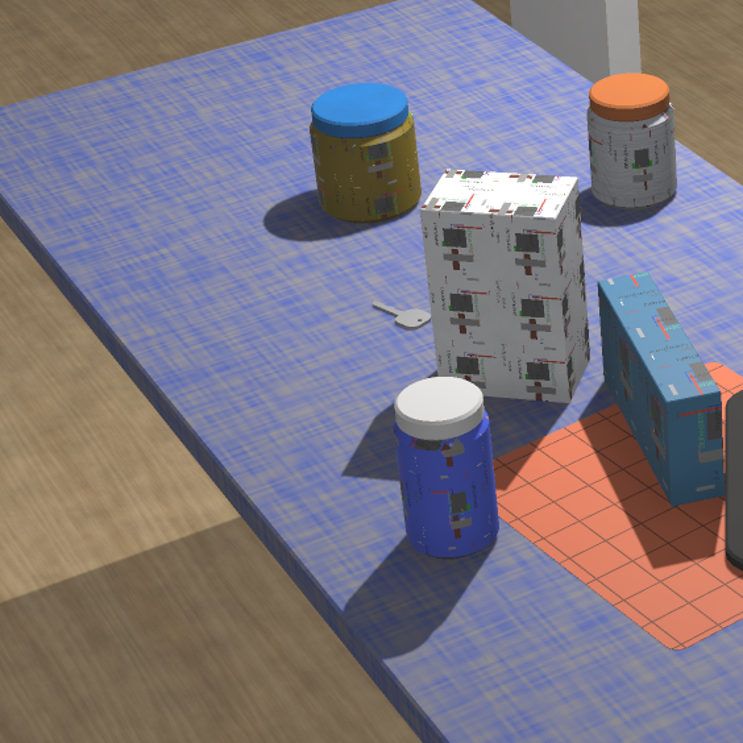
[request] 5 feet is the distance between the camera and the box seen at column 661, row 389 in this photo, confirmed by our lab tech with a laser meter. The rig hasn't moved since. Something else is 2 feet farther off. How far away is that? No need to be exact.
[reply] That would be 7 feet.
